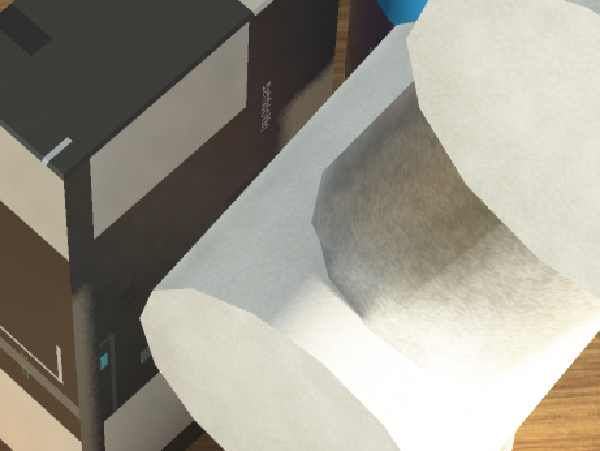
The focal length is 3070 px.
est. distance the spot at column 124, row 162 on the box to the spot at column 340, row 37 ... 225 mm.
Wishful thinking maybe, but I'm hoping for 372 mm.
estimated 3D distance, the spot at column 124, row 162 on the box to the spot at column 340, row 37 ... 225 mm.
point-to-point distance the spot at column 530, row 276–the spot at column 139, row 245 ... 181 mm.
